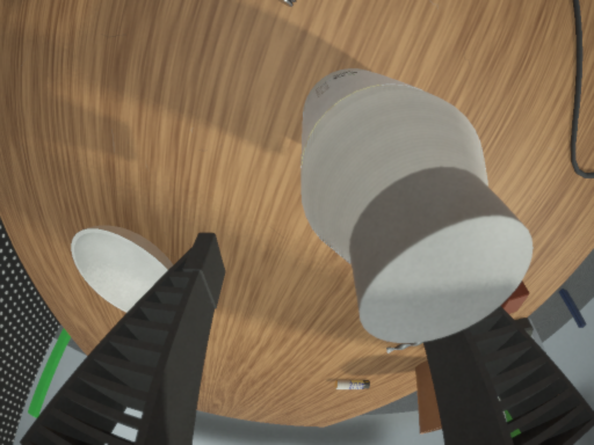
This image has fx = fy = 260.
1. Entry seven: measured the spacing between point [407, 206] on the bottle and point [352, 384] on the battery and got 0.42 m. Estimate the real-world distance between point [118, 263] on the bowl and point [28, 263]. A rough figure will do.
approximately 0.23 m
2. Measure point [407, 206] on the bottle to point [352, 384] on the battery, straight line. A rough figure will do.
0.42 m
